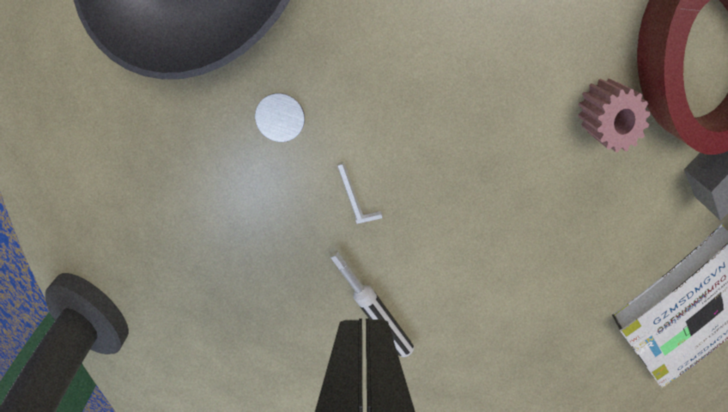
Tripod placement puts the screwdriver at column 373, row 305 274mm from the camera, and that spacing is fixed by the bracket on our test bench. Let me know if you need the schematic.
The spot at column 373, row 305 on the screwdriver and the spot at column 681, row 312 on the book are 308mm apart.
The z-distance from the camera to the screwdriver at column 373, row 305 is 274mm.
